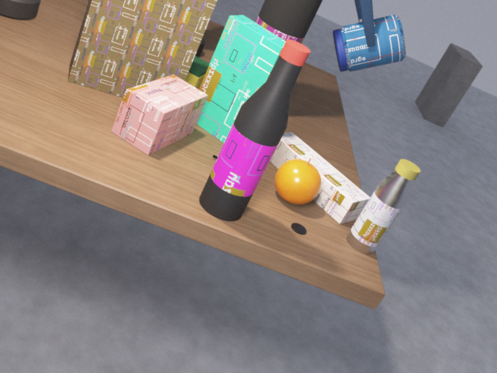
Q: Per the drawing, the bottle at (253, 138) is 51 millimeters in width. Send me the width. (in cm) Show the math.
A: Physical span ~ 5.1 cm (from the question)
So the width is 5.1 cm.
